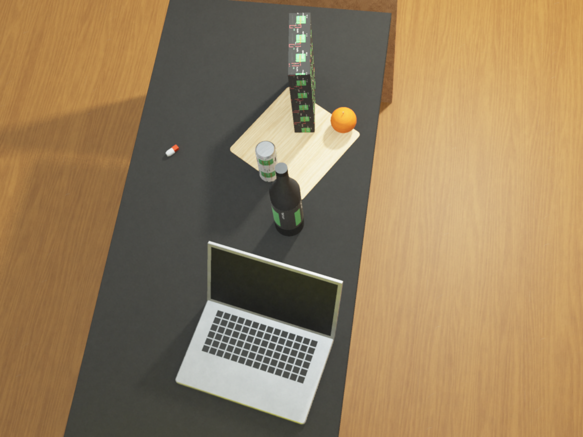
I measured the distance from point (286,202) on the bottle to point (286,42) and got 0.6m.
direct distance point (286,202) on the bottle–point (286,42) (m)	0.6
